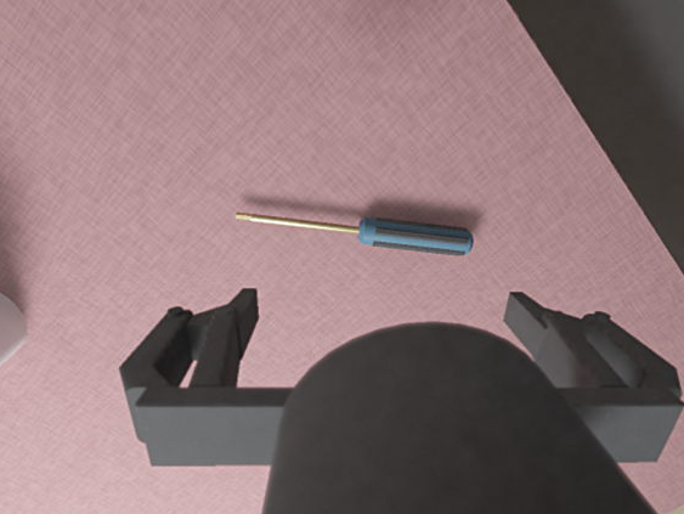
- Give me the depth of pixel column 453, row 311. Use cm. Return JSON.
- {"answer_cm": 27}
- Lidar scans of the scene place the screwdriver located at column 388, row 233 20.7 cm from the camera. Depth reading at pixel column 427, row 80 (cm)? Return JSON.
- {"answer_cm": 19.4}
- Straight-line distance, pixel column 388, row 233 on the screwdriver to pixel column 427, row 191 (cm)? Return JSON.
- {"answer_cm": 3.8}
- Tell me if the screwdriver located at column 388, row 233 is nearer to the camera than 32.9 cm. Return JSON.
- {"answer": true}
